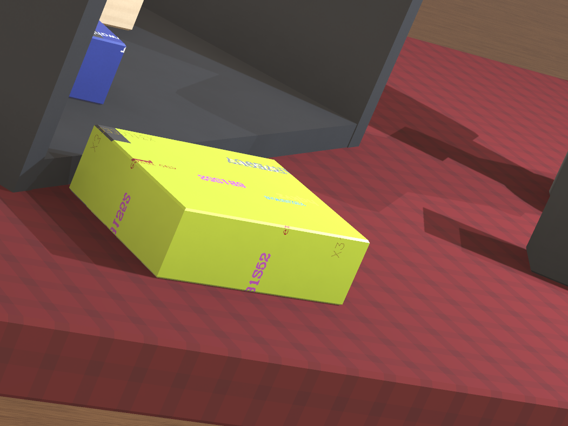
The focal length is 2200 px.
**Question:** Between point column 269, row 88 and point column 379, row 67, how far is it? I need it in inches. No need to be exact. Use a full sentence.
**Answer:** Point column 379, row 67 and point column 269, row 88 are 2 inches apart.

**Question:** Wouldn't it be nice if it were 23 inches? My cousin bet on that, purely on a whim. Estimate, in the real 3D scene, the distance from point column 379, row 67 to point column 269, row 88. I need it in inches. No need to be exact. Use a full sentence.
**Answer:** The direct distance between point column 379, row 67 and point column 269, row 88 works out to 2 inches.

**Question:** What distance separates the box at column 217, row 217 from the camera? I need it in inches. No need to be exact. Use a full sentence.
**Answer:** The depth of the box at column 217, row 217 is 32 inches.

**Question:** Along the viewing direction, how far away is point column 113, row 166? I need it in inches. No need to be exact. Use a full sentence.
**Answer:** The depth of point column 113, row 166 is 33 inches.

